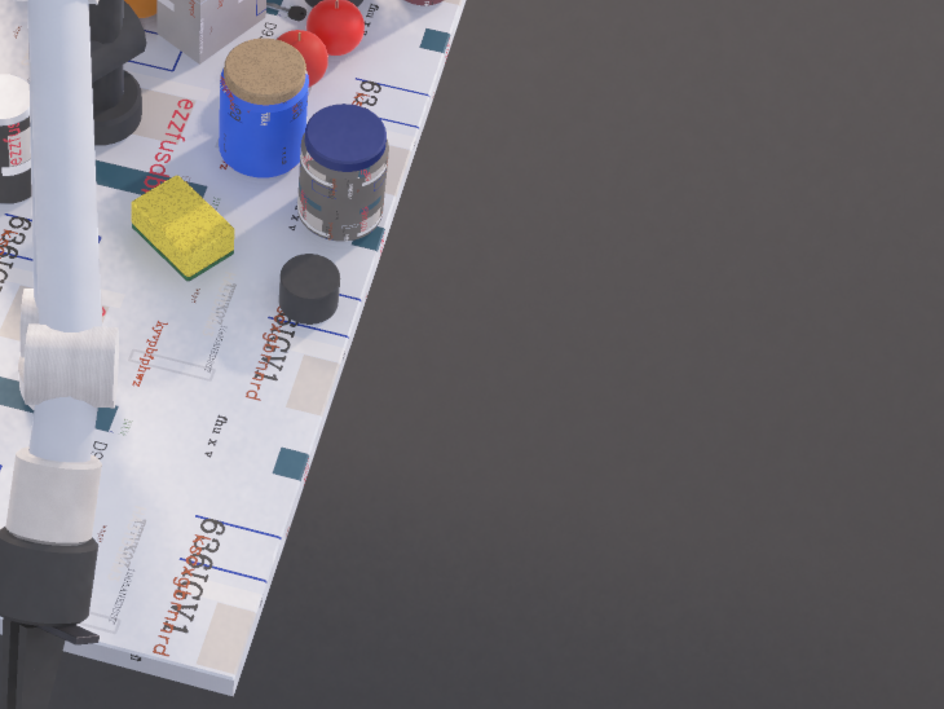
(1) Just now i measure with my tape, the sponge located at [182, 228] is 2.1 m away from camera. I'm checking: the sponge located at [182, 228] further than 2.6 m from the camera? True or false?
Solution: false
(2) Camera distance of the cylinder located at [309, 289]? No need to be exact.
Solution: approximately 2.1 m
